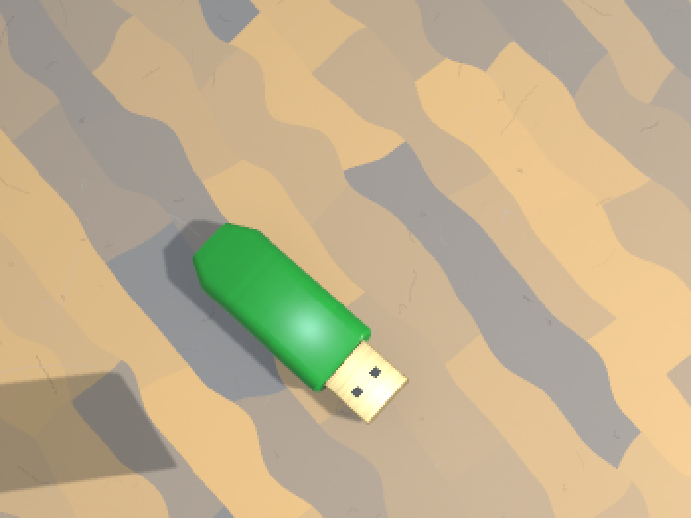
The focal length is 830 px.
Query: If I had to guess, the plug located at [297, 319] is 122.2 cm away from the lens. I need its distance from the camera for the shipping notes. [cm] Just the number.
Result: 16.8
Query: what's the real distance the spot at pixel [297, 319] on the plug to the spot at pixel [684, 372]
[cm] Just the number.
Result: 7.9
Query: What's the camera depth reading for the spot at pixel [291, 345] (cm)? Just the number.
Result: 16.7
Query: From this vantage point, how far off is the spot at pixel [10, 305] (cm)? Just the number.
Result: 18.6
